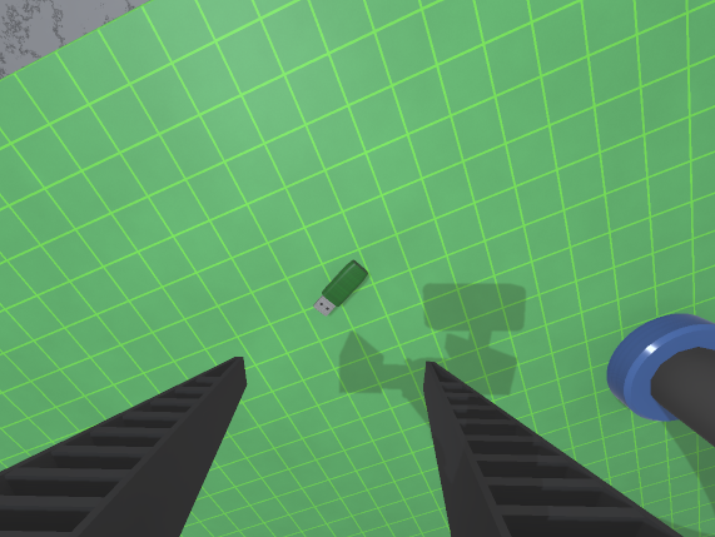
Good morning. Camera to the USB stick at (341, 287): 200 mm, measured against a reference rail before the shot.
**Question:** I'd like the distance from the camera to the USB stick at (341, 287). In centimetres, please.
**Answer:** 20

